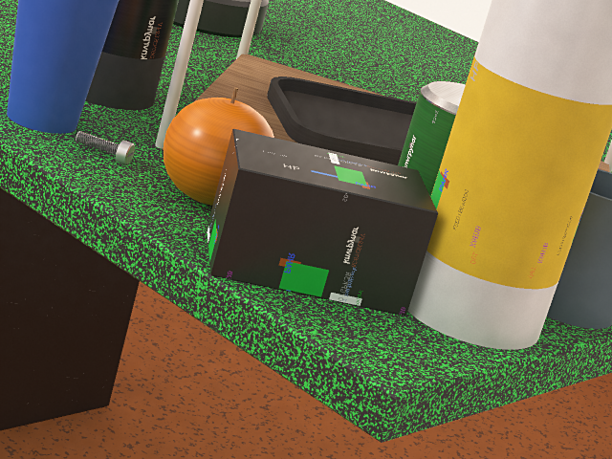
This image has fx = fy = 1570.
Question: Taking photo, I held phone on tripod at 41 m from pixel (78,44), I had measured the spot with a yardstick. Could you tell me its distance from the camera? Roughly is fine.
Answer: That 41 m doesn't fit this picture. I'd estimate 41 in.

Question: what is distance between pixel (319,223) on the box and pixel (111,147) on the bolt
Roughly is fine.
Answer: 8 in

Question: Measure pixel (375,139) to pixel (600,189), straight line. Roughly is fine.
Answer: 9 in

